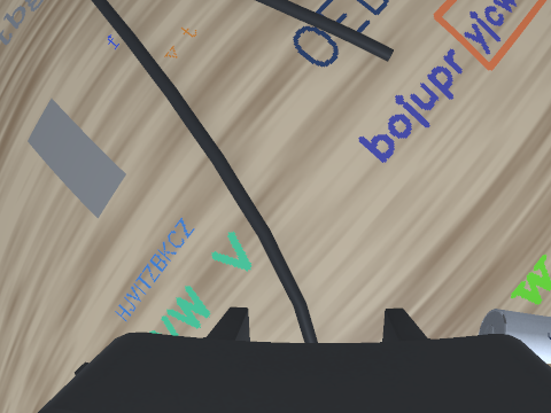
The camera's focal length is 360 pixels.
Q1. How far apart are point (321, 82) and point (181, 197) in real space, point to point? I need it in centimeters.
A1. About 5.9 cm.

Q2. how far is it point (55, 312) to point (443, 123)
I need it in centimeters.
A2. About 16.7 cm.

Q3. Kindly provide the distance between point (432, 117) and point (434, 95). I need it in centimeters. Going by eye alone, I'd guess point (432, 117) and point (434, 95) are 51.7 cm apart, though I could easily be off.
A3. About 0.7 cm.

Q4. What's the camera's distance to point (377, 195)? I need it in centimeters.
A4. About 11.2 cm.

